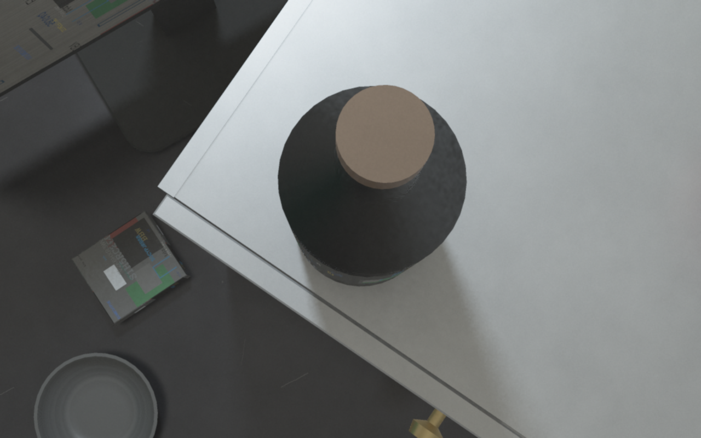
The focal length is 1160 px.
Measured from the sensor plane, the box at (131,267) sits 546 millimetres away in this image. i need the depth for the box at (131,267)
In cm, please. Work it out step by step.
Distance from the camera = 54.6 cm, as given
So the depth is 54.6 cm.
